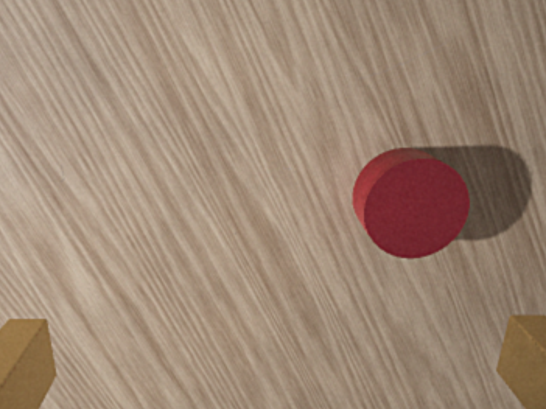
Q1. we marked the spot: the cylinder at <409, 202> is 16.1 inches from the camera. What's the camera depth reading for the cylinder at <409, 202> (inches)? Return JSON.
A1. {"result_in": 16.1}

